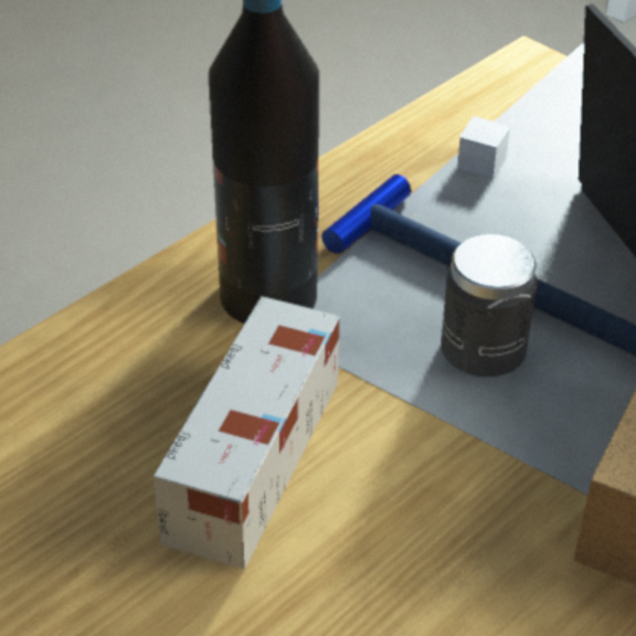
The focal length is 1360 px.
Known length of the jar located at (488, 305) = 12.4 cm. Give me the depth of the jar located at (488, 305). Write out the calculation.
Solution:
Real span ≈ 12.4 cm, as given
Edge pixels: (479, 376), (497, 237)
Span in pixels = sqrt((497 - 479)^2 + (376 - 237)^2) = 140 px
Distance = focal length * real span / span in pixels = 1360 * 12.4 / 140 = 120.5 cm
